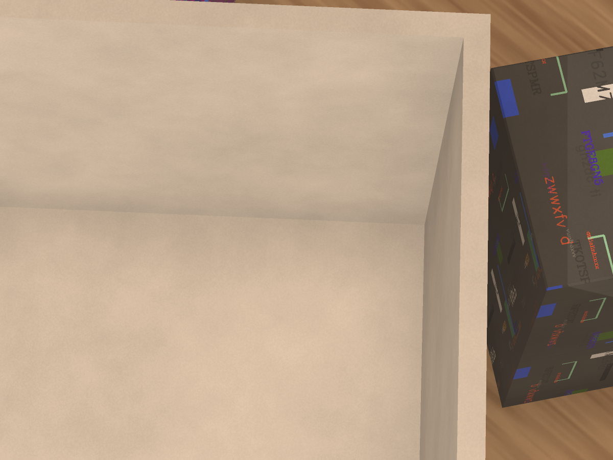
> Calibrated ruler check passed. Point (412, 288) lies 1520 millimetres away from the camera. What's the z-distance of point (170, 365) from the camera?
In camera coordinates, point (170, 365) has a depth of 1499 millimetres.
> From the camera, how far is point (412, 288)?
Point (412, 288) sits 1520 millimetres from the camera.
